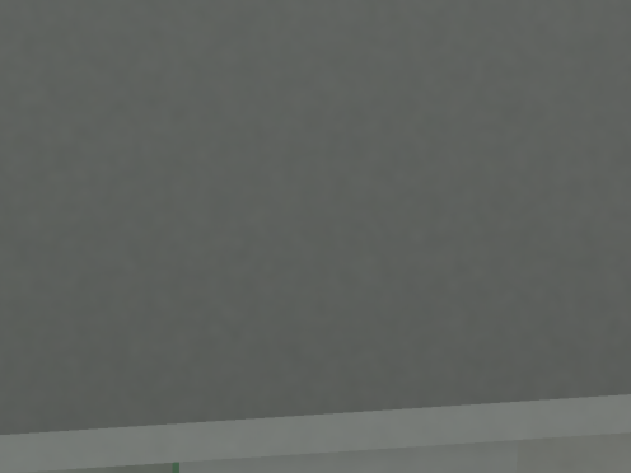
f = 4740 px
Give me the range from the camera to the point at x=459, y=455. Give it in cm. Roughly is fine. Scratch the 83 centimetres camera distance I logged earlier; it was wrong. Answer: 77 centimetres
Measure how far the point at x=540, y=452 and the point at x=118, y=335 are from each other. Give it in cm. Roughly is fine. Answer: 16 centimetres
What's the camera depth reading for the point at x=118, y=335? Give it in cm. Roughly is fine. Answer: 72 centimetres
